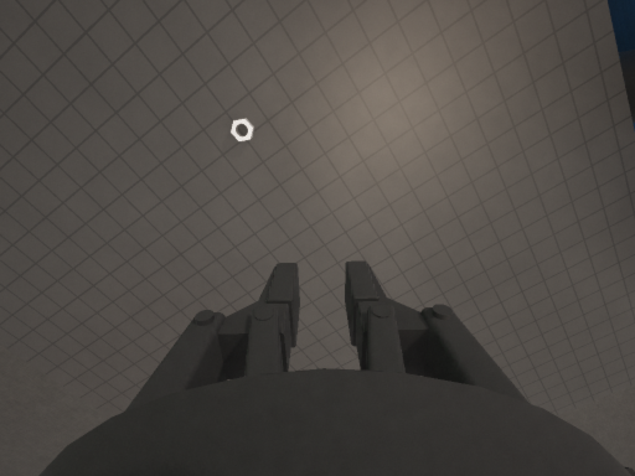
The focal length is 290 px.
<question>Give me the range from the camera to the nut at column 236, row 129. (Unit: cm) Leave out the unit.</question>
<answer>28.8</answer>
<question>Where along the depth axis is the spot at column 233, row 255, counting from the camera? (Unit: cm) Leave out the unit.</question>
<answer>35.1</answer>
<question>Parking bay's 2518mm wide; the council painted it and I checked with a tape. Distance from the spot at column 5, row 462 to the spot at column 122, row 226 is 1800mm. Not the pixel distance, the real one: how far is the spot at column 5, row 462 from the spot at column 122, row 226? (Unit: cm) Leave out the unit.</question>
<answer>180</answer>
